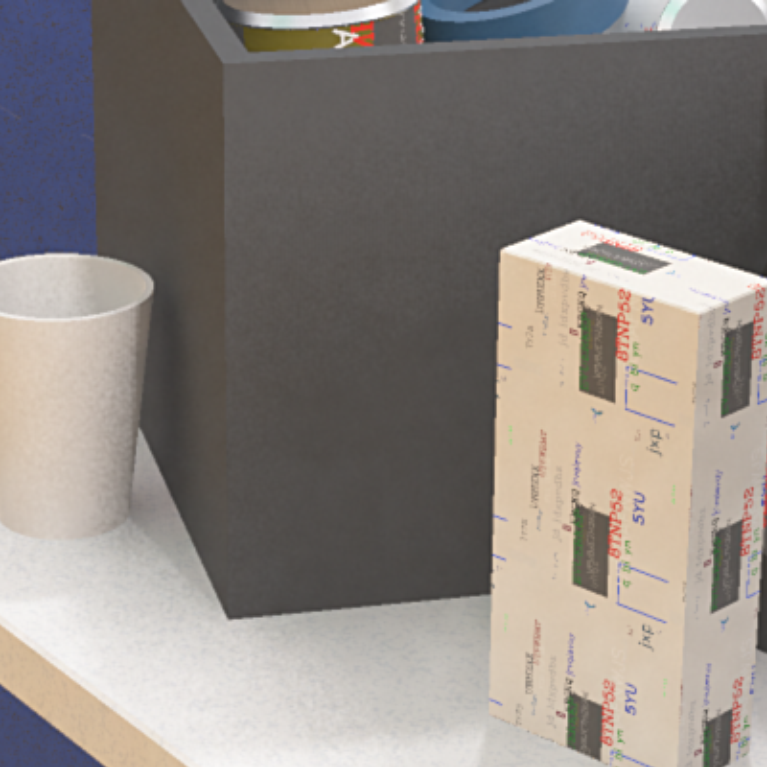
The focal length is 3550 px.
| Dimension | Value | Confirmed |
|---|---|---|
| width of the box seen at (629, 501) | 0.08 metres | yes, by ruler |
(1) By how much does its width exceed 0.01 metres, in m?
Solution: 0.07
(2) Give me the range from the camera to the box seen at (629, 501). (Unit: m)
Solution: 1
